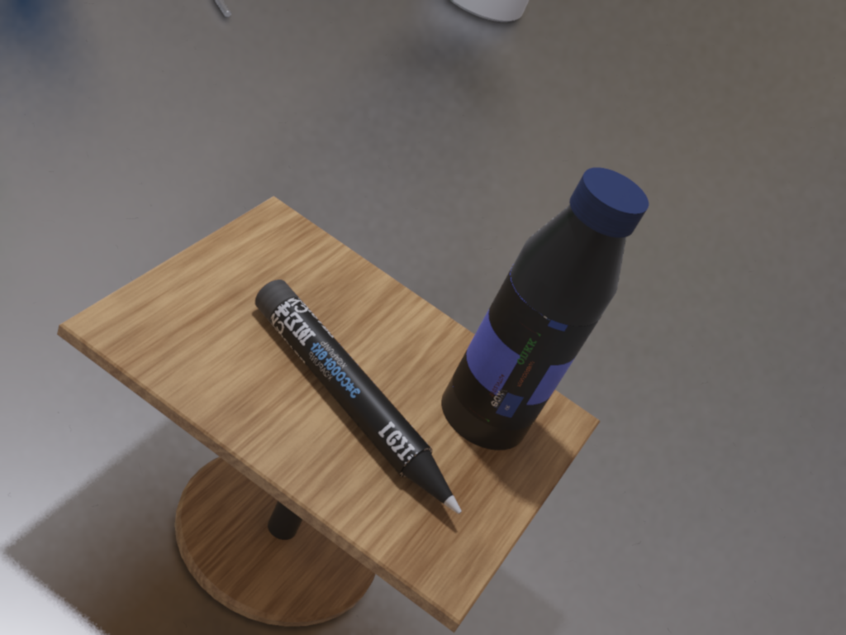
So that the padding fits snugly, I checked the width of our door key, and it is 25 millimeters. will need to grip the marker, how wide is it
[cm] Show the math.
Depth ≈ 49.9 cm
Edges: (347, 412), (377, 386)
Size in the image = sqrt((377 - 347)^2 + (412 - 386)^2) = 40 px
Focal length ≈ 1100 px
Physical size = depth * size in the image / focal length = 49.9 * 40 / 1100 = 1.8 cm
